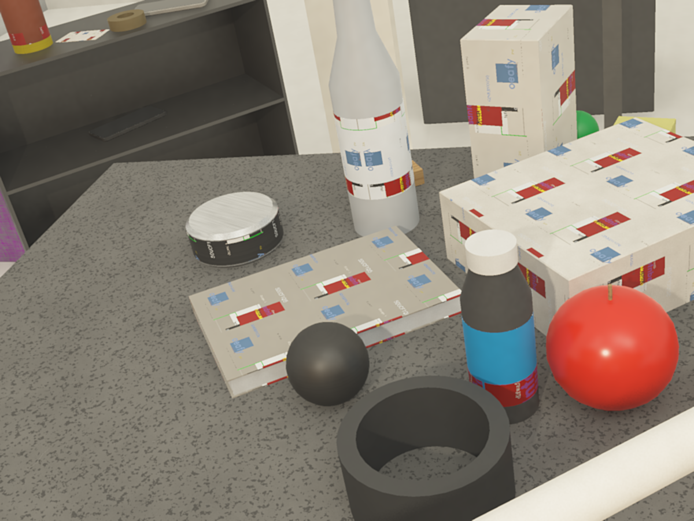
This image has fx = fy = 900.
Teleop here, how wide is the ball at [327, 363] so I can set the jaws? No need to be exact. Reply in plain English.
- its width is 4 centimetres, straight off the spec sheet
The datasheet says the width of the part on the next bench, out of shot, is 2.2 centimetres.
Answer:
Using the given value, 4 centimetres.
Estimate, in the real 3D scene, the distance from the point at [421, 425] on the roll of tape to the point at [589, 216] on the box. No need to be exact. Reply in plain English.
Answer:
I get 15 centimetres.
